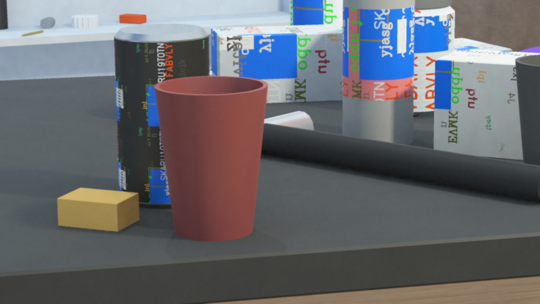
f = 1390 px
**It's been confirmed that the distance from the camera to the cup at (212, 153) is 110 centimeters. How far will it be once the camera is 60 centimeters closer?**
That would be 50 centimeters.

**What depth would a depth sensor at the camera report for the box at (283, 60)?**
The camera is 170.7 centimeters from the box at (283, 60).

